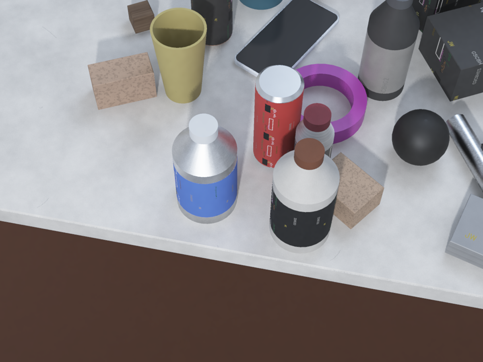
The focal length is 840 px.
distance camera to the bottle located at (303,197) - 85.6 centimetres.
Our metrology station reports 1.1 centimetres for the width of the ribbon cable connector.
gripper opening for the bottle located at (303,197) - 6.7 centimetres.
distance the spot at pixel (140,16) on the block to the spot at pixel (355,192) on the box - 37.8 centimetres.
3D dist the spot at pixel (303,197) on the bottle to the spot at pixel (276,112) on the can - 11 centimetres.
